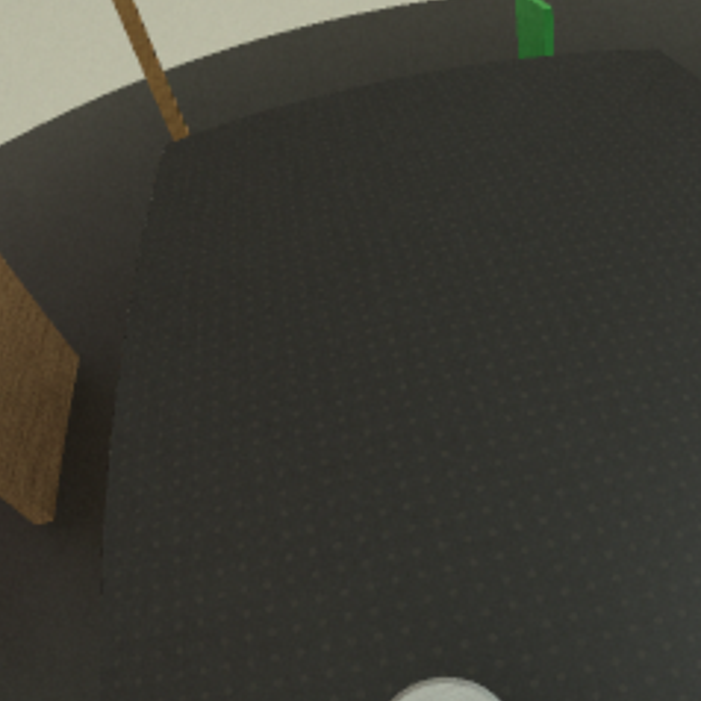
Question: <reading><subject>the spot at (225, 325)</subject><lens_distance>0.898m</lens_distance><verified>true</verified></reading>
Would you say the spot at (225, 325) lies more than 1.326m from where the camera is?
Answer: no

